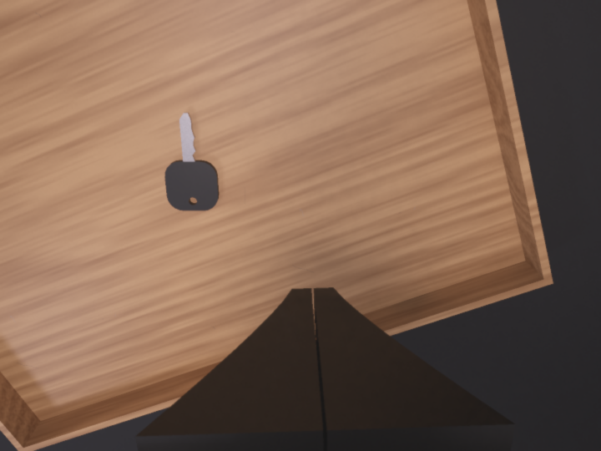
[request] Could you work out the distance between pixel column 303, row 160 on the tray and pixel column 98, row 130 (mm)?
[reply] 98 mm
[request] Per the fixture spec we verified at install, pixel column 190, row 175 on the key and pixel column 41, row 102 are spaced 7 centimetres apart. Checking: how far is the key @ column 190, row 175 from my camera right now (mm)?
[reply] 213 mm
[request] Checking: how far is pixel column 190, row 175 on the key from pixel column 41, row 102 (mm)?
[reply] 70 mm
